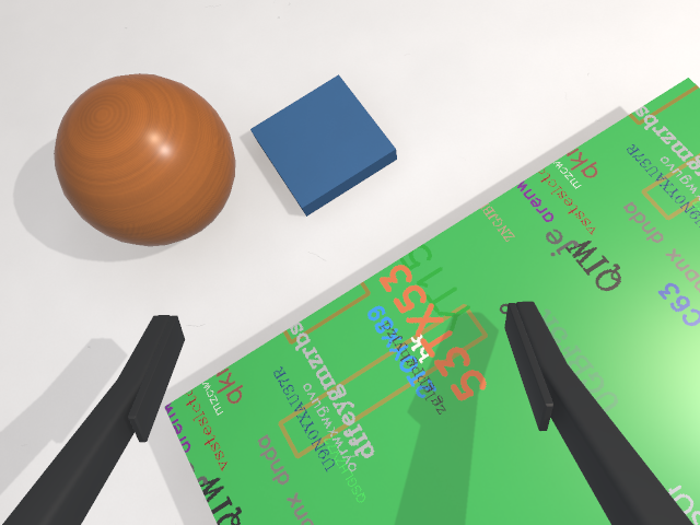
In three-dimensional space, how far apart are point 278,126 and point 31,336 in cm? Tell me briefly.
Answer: The distance is about 14.2 cm.
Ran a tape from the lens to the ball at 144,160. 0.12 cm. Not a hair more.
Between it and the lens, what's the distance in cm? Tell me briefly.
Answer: Roughly 18.2 cm. The 0.12 cm figure must have the wrong number or unit.
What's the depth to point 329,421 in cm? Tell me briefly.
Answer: Its depth is about 18.1 cm.
